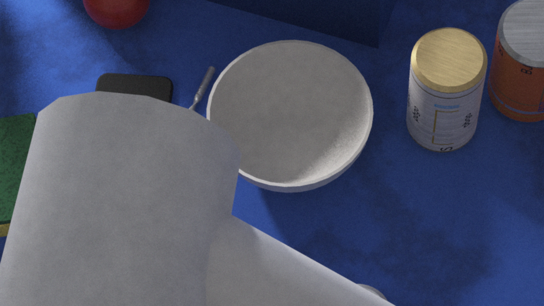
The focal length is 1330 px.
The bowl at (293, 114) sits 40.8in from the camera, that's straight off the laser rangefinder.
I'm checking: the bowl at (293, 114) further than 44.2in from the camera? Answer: No.
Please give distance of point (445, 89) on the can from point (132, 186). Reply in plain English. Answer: I get 18.4in.
